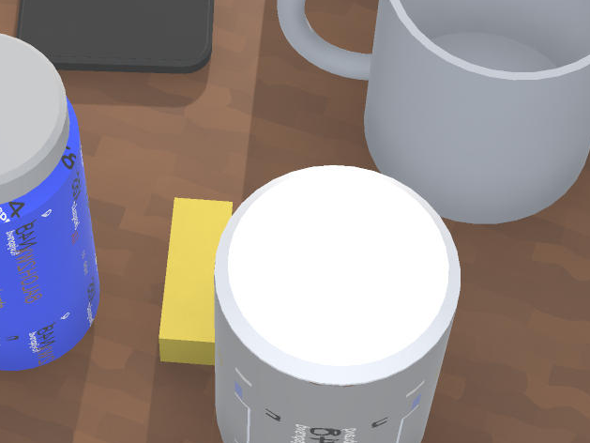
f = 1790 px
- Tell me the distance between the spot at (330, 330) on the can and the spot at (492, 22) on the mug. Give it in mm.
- Approximately 217 mm
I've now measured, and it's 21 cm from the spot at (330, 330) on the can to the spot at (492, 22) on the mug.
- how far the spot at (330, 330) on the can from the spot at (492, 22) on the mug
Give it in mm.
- 210 mm
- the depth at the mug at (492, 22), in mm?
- Approximately 676 mm
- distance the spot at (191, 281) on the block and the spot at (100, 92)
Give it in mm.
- Approximately 97 mm
